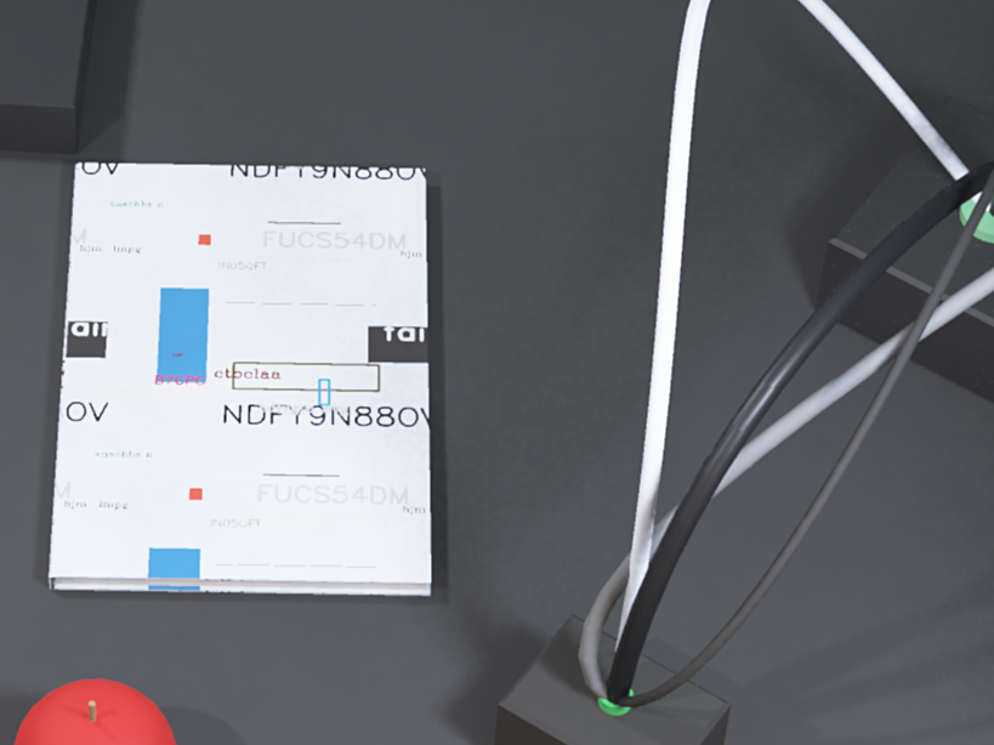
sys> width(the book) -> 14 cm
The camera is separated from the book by 143 cm.
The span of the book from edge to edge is 14 cm.
